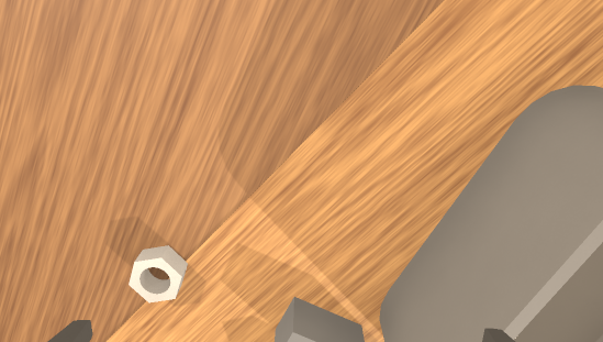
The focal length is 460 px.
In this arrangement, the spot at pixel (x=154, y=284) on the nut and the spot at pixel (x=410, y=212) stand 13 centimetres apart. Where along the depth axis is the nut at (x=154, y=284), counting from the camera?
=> 22.3 centimetres.
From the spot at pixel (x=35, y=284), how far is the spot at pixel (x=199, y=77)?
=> 14.1 centimetres.
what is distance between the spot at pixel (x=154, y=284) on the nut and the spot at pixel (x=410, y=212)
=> 13 centimetres.
